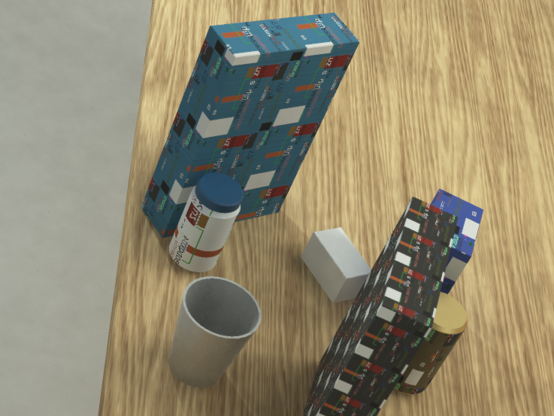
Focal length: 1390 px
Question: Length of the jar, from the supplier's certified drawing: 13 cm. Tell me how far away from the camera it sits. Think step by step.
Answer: Physical span ≈ 13.0 cm (as stated)
Edge pixels: (185, 269), (226, 175)
Apparent span = √((226 − 185)² + (269 − 175)²) = 103 px
Depth = focal length × physical span ÷ apparent span = 1390 × 13.0 ÷ 103 = 175.4 cm
